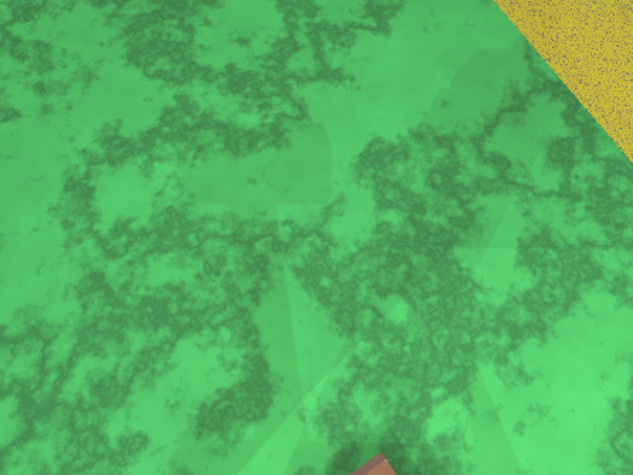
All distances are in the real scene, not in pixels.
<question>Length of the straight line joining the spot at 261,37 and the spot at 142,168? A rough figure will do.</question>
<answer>16 centimetres</answer>
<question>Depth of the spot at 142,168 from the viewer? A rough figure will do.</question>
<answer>39 centimetres</answer>
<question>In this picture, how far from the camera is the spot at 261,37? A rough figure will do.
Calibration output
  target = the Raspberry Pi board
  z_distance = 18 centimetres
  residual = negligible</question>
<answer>43 centimetres</answer>
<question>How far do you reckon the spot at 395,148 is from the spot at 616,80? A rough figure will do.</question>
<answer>119 centimetres</answer>
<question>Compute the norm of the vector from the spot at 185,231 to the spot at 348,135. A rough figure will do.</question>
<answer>15 centimetres</answer>
